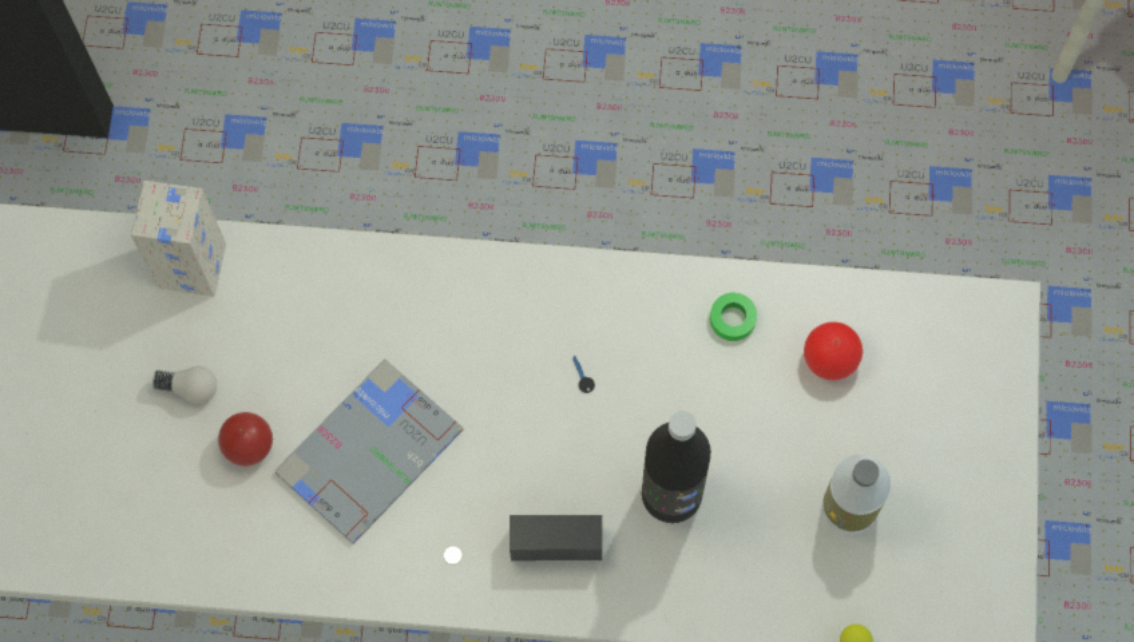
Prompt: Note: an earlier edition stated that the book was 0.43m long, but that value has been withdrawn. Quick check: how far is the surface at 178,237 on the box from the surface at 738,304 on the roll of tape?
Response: Roughly 0.71m in a straight line.

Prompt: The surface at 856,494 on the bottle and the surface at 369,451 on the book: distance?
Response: Straight line: 0.61m.

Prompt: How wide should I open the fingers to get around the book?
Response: Just about 0.14m.

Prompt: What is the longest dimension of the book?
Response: 0.2m end to end.

